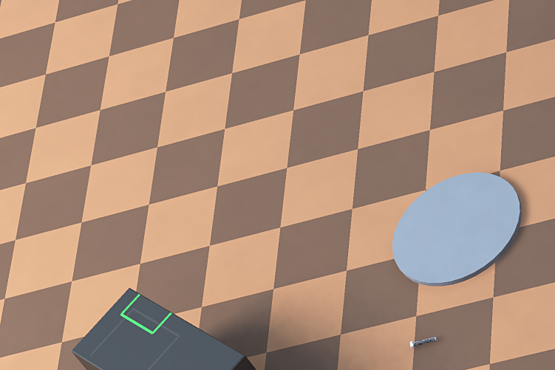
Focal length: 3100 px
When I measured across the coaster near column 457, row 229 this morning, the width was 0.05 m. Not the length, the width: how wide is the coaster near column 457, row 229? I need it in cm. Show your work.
Actual span ≈ 5.0 cm (given)
There's nothing to calculate: the width is 5.0 cm.
